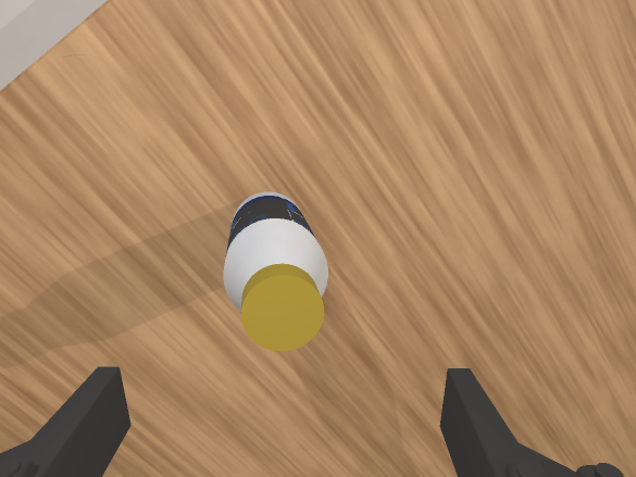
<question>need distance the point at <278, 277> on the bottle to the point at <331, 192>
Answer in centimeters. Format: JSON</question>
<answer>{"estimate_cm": 14.1}</answer>
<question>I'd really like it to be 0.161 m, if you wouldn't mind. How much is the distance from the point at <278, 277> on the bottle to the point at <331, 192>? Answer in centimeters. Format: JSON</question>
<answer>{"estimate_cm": 14.1}</answer>
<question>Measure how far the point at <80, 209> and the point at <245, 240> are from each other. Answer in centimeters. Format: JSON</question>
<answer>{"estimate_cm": 13.9}</answer>
